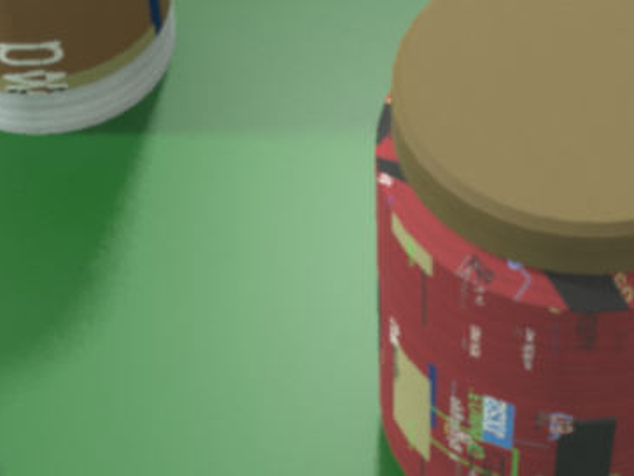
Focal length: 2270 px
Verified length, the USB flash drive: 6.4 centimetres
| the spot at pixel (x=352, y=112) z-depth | 58.6 centimetres. |
